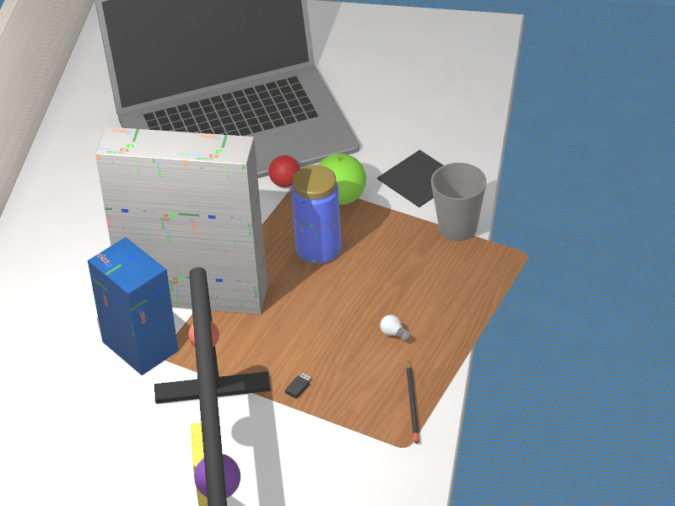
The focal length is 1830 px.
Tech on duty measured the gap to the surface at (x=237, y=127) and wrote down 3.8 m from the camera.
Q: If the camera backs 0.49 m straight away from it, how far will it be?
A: 4.29 m
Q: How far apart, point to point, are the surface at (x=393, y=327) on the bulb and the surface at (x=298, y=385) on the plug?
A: About 0.21 m
